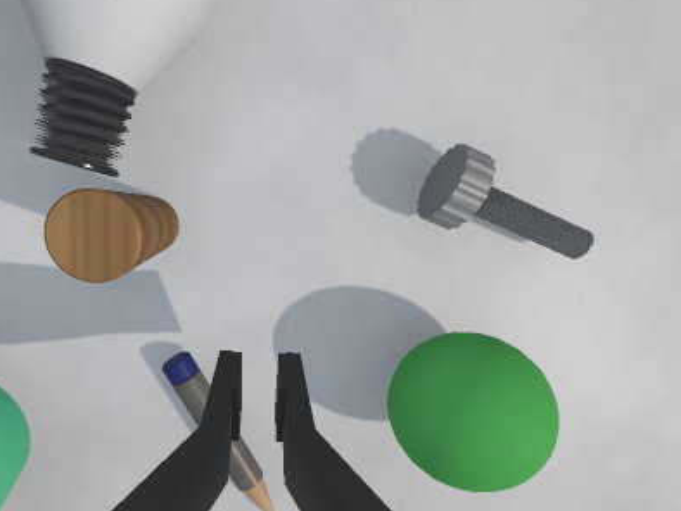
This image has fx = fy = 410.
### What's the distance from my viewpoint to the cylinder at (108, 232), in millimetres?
~85 millimeters

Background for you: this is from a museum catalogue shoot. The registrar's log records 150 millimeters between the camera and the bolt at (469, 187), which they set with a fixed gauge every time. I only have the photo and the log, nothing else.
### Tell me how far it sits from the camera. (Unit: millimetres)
150 millimeters

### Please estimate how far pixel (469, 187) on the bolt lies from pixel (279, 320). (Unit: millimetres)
~85 millimeters

